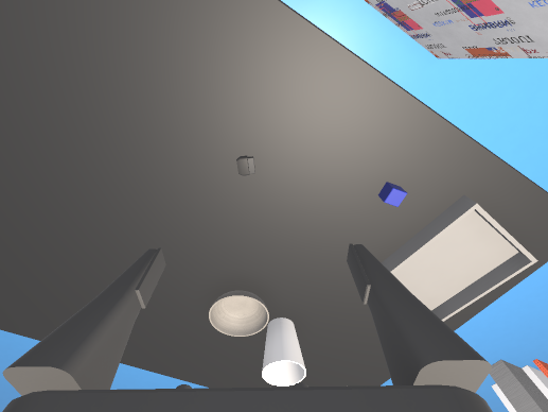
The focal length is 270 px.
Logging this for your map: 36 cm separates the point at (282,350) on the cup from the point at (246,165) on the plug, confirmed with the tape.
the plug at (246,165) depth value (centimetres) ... 41
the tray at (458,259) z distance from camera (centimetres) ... 53
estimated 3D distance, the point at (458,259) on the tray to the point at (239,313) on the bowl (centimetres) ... 45
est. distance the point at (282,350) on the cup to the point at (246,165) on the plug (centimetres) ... 36
